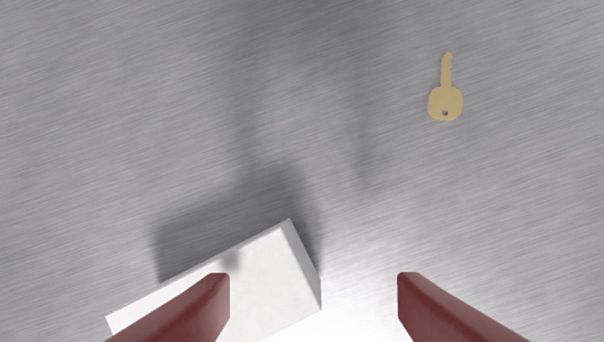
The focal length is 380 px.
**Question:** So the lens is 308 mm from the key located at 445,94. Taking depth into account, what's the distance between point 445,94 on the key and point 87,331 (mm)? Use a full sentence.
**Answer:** A string stretched from point 445,94 on the key to point 87,331 would measure 352 mm.

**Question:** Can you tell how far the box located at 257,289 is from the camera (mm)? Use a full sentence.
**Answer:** In camera coordinates, the box located at 257,289 has a depth of 230 mm.

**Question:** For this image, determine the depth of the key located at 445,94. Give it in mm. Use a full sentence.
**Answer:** Seen from the camera, the key located at 445,94 lies at a depth of 308 mm.

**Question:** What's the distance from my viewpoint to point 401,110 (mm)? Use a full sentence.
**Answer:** Seen from the camera, point 401,110 lies at a depth of 313 mm.

